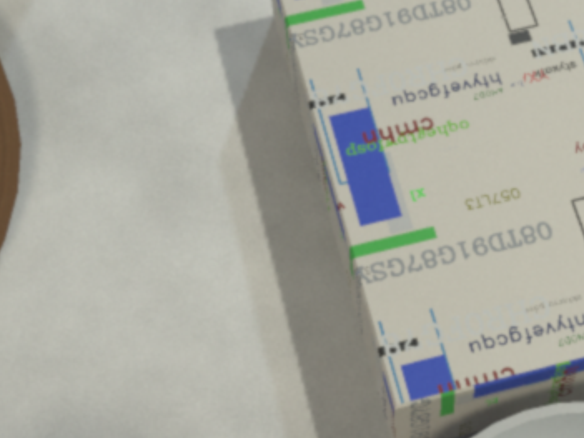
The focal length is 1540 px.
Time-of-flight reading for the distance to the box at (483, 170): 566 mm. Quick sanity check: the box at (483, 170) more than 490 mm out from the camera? yes
